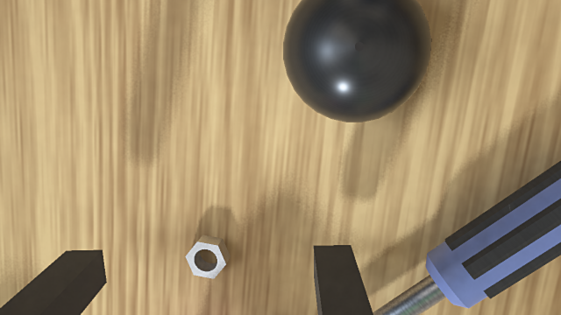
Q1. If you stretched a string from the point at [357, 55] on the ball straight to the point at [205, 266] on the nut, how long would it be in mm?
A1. 96

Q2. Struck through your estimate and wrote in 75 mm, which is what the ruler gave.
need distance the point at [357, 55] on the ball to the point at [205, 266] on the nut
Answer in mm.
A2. 75

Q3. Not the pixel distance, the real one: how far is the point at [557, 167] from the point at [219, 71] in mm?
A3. 85

